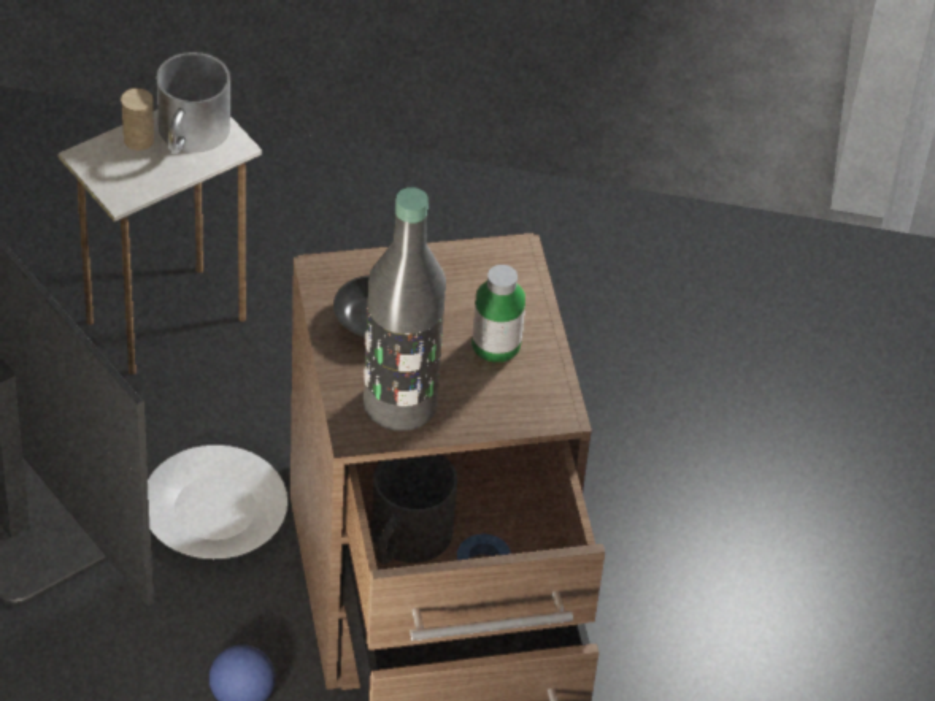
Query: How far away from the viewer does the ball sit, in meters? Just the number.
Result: 3.21
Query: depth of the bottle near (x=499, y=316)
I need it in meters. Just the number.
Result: 3.01
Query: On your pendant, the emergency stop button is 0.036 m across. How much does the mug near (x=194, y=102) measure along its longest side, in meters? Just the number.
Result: 0.11
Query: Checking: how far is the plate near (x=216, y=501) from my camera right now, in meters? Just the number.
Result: 3.43
